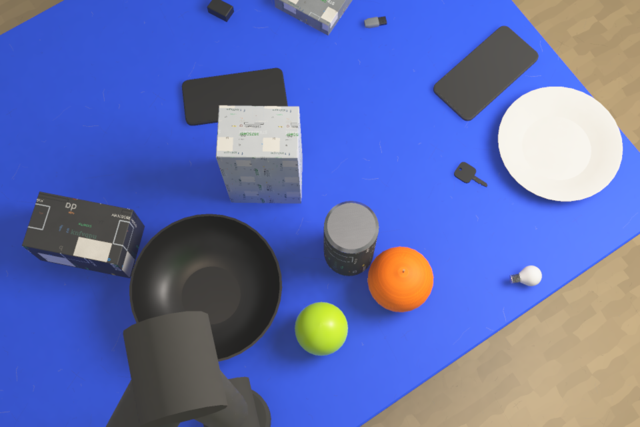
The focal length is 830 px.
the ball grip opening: 65 millimetres
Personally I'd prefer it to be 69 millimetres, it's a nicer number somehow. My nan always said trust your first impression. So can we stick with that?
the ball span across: 65 millimetres
